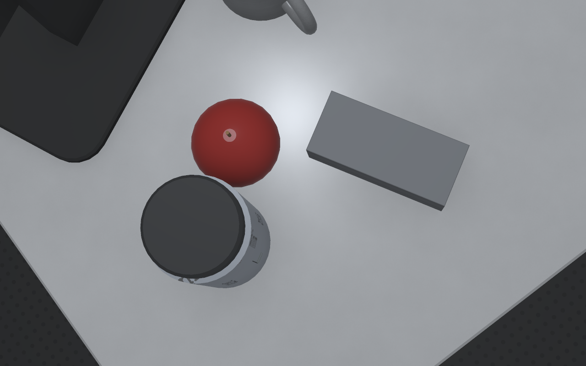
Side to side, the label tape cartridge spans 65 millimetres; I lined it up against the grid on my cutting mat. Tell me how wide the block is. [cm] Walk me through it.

Distance ~ 66.8 cm
Edges: (373, 183), (400, 117)
Size in the image = sqrt((400 - 373)**2 + (183 - 117)**2) = 71 px
Focal length ~ 940 px
Real size = distance * size in the image / focal length = 66.8 * 71 / 940 = 5.0 cm
